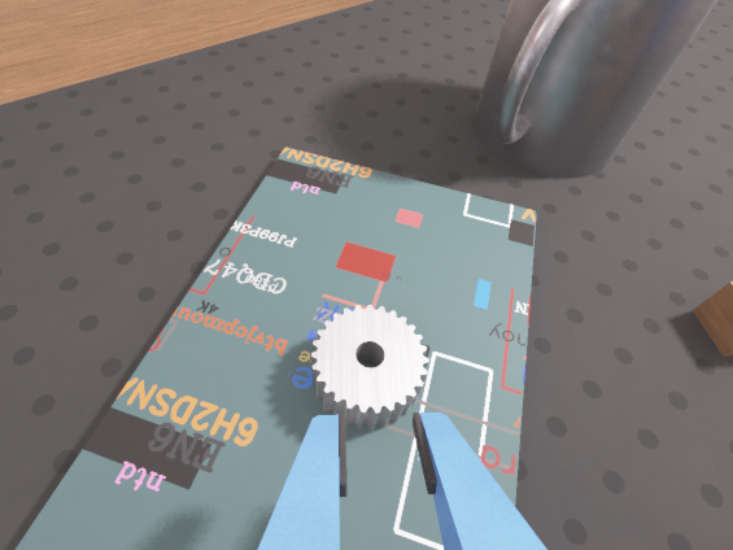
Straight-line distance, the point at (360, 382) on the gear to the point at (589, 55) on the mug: 18.6 centimeters.
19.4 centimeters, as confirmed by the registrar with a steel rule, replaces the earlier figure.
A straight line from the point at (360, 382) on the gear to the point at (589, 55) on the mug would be 19.4 centimeters long.
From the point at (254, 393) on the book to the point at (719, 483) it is 18.2 centimeters.
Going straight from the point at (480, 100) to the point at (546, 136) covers 5.7 centimeters.
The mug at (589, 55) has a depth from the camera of 21.4 centimeters.
